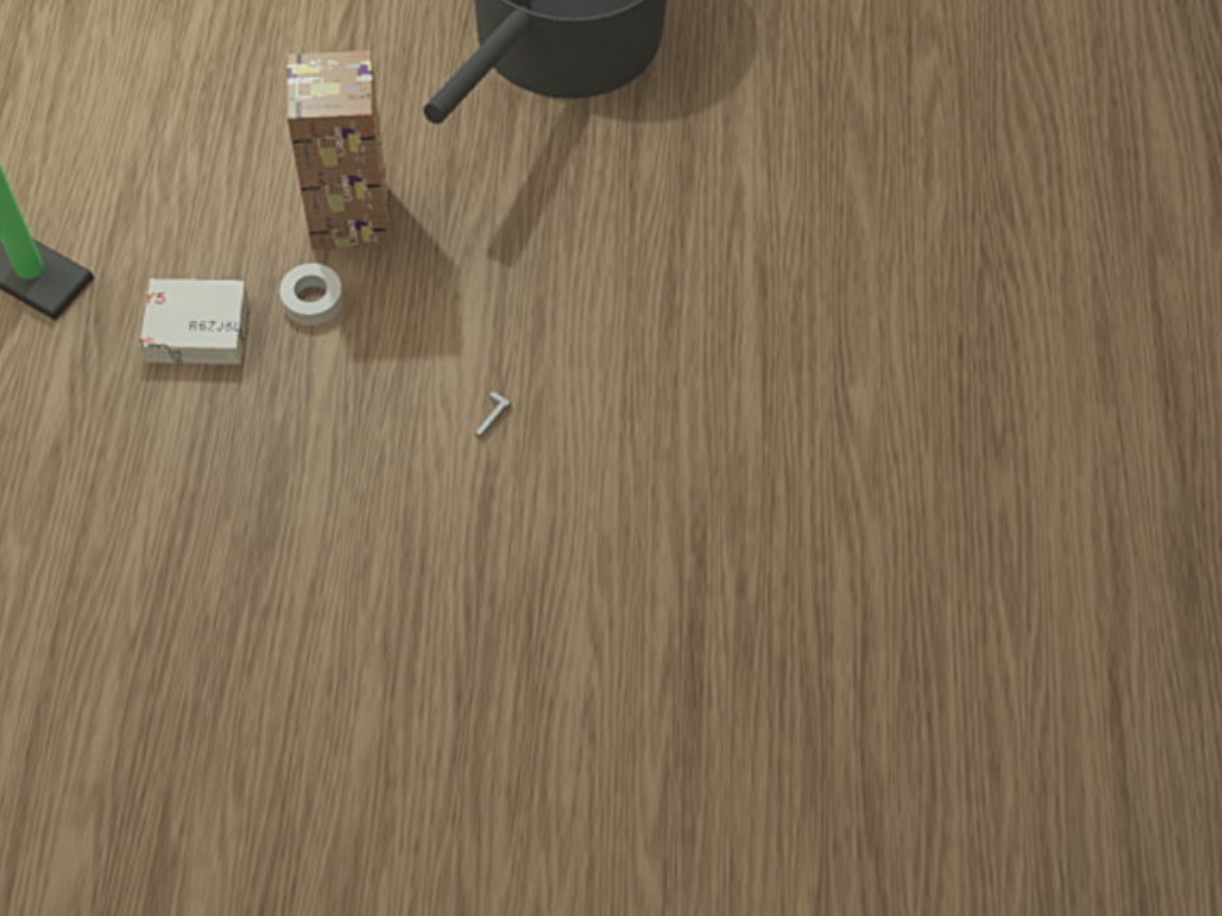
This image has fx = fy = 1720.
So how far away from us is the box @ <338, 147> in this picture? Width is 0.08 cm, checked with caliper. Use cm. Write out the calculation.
0.08 cm can't be right, so I'll go by the picture.
Real size ≈ 7.7 cm
Edge pixels: (295, 155), (380, 145)
Apparent size = √((380 − 295)² + (155 − 145)²) = 86 px
Depth = focal length × real size / apparent size = 1720 × 7.7 / 86 = 154.0 cm
